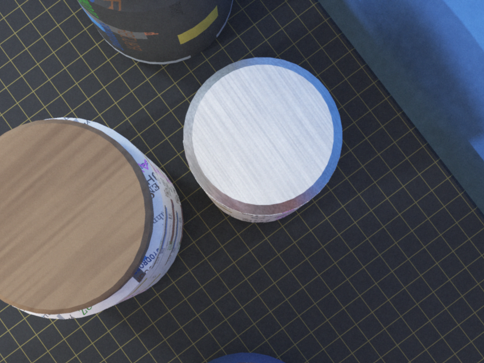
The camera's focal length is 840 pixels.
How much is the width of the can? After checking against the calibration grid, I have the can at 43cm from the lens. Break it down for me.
Distance = 43.0 cm (from the question)
Edges: (199, 184), (325, 88)
Apparent span = √((325 - 199)² + (184 - 88)²) = 158 px
Actual span = distance × apparent span / focal length = 43.0 × 158 / 840 = 8.1 cm
